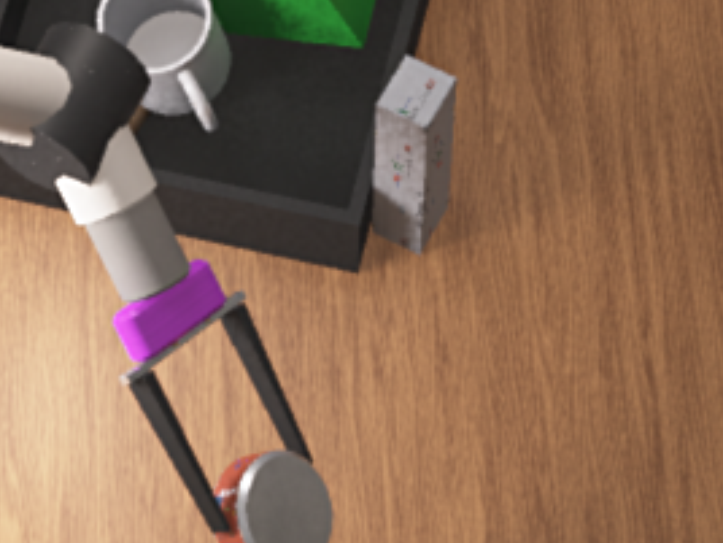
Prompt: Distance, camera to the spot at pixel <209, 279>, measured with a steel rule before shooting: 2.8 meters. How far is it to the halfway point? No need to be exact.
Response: 1.4 meters.

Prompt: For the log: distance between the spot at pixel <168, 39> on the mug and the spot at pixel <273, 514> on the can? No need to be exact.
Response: Approx. 0.4 meters.

